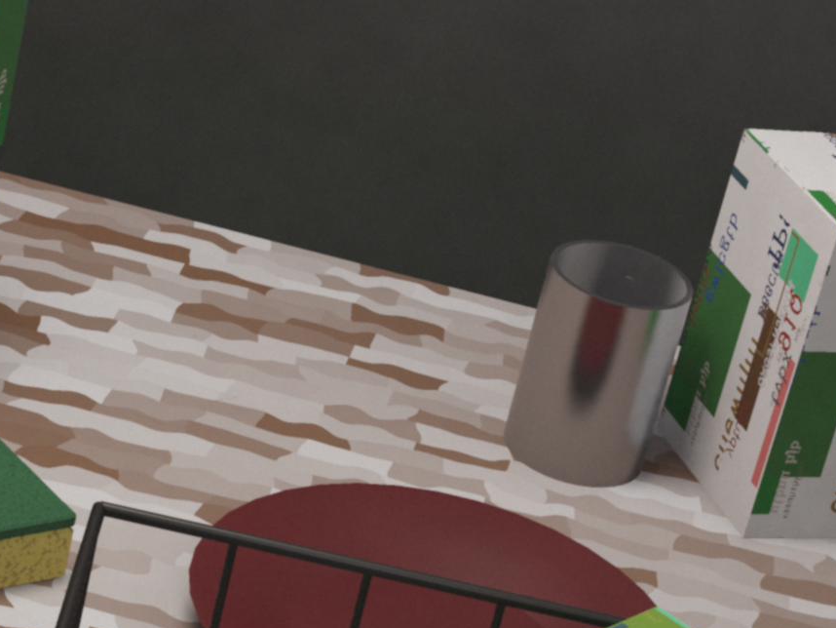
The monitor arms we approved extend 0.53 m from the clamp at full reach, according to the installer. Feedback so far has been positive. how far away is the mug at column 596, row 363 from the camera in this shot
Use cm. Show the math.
Real span ≈ 11.4 cm
Edges: (563, 481), (630, 246)
Apparent span = √((630 − 563)² + (481 − 246)²) = 244 px
Focal length ≈ 3240 px
Distance = focal length × real span / apparent span = 3240 × 11.4 / 244 = 151.4 cm
